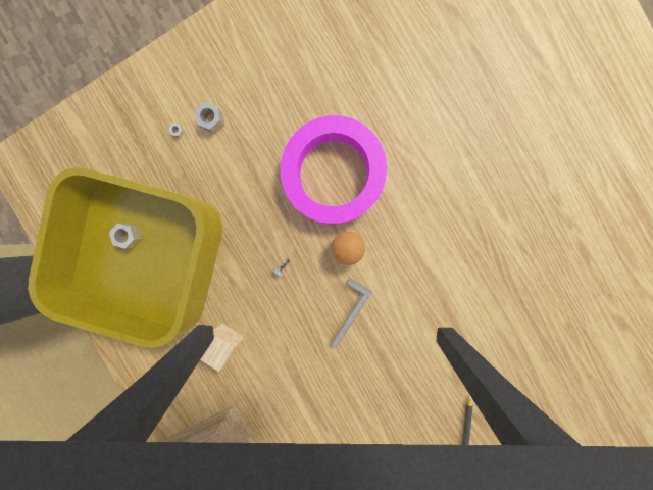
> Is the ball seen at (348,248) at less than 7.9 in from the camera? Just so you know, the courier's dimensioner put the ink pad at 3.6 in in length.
Nope.
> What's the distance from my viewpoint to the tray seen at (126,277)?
About 11.9 in.
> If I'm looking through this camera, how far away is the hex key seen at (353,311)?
About 11.3 in.
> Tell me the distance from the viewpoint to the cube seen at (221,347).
About 10.7 in.
